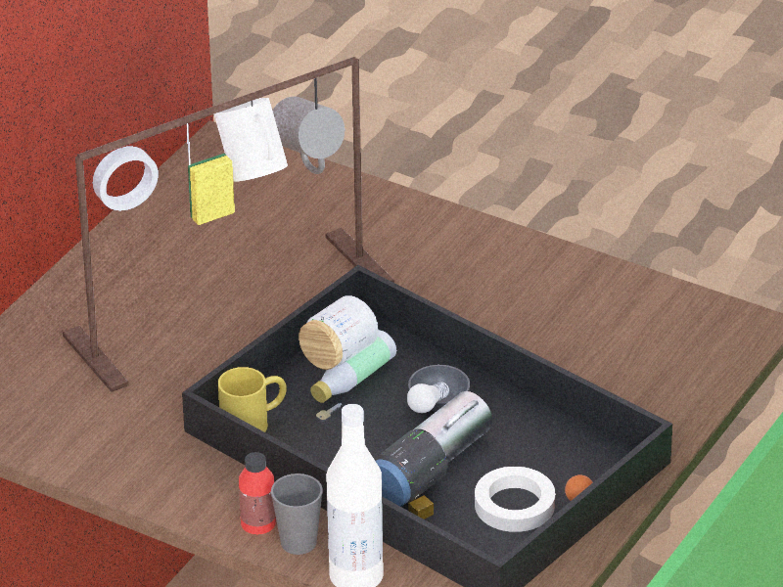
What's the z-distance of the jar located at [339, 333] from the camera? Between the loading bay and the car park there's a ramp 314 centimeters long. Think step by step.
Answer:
True size ≈ 11.7 cm
Opposite edges: (306, 354), (371, 311)
Size in pixels = √((371 - 306)² + (354 - 311)²) = 78 px
Focal length ≈ 3560 px
Depth = focal length × true size / size in pixels = 3560 × 11.7 / 78 = 534.0 cm
